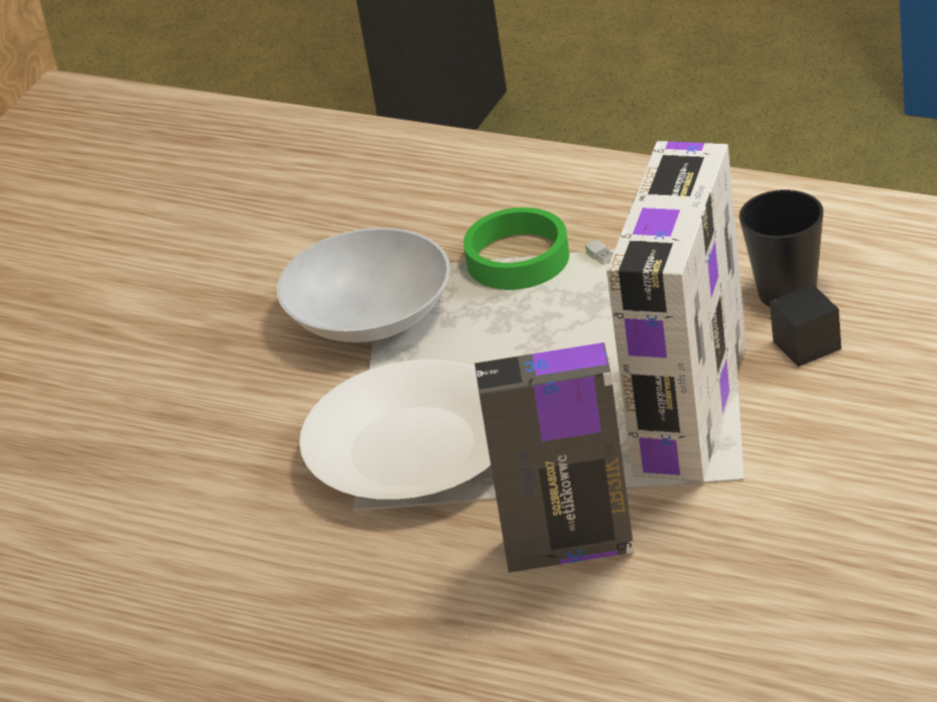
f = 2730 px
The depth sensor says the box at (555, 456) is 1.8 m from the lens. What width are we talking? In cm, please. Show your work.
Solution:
Depth ≈ 180.0 cm (from the question)
Endpoints: (490, 468), (620, 447)
Apparent span = √((620 − 490)² + (468 − 447)²) = 132 px
Actual span = depth × apparent span / focal length = 180.0 × 132 / 2730 = 8.7 cm
